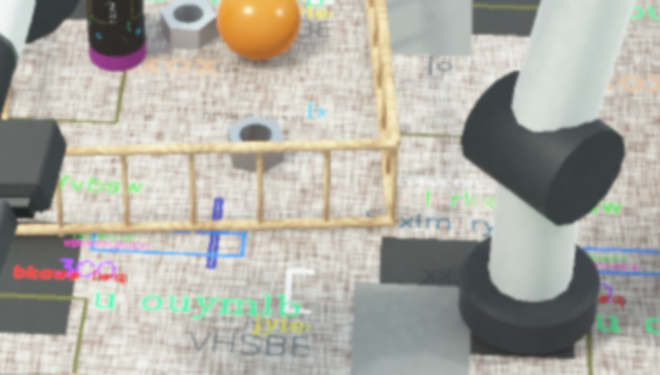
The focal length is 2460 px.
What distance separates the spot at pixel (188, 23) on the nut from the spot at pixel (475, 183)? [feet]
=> 0.9
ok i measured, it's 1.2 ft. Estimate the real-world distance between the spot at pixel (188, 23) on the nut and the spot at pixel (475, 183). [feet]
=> 1.2
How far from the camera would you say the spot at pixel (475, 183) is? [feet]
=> 8.1
